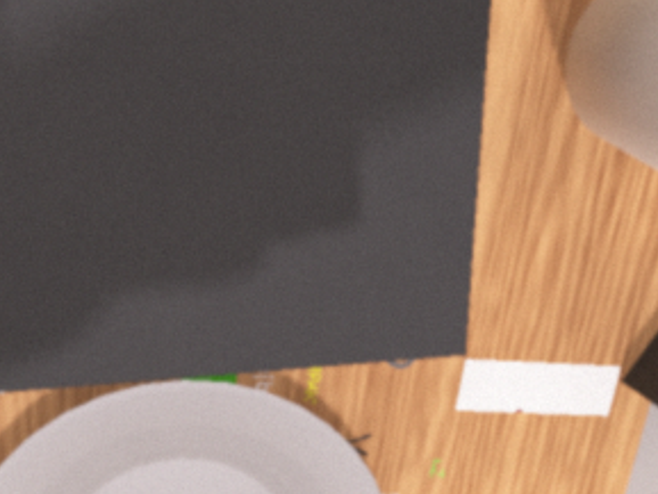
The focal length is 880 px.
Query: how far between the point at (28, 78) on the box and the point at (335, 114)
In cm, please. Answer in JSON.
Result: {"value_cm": 7.1}
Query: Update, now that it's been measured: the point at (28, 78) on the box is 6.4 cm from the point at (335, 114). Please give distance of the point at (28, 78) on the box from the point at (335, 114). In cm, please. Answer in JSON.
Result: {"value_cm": 6.4}
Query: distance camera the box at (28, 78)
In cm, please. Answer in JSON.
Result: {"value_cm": 17.5}
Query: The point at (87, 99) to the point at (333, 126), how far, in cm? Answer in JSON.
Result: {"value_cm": 5.2}
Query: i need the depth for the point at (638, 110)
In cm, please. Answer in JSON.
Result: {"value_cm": 22.1}
